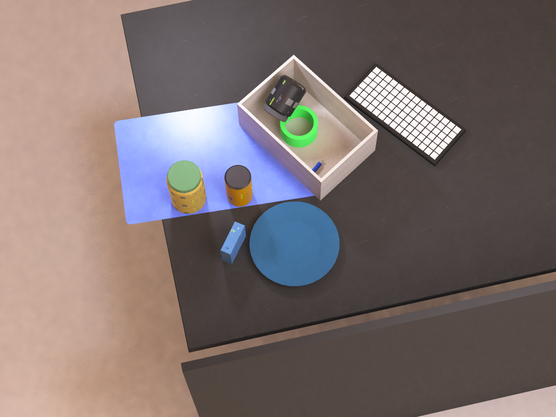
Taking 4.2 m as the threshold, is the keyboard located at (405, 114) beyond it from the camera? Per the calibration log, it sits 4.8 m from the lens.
Yes
